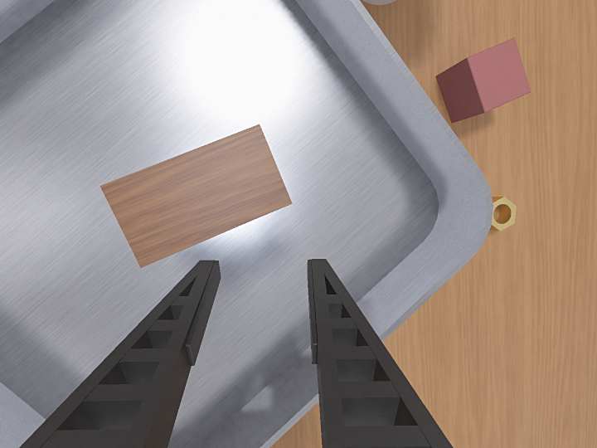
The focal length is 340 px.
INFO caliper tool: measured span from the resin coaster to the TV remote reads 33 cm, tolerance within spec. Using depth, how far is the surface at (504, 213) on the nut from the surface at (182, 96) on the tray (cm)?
~21.3 cm
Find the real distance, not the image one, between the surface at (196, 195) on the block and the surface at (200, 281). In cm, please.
~7.9 cm
